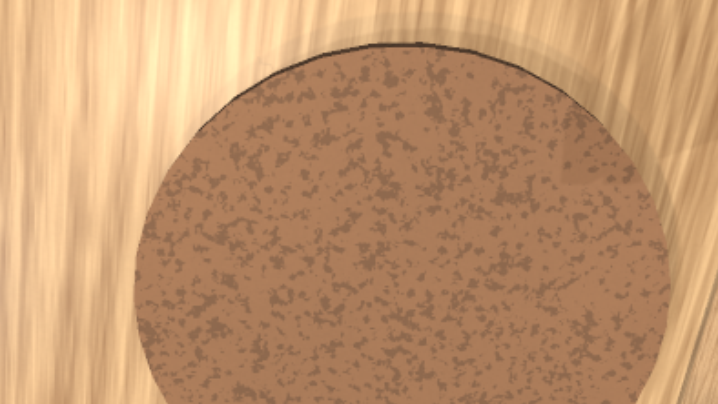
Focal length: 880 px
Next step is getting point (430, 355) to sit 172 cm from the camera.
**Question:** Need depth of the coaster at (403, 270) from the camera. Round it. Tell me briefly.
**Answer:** Roughly 15 cm.

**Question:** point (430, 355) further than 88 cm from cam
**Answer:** No

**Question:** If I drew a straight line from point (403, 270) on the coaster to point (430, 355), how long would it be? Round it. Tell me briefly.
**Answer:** Straight line: 2 cm.

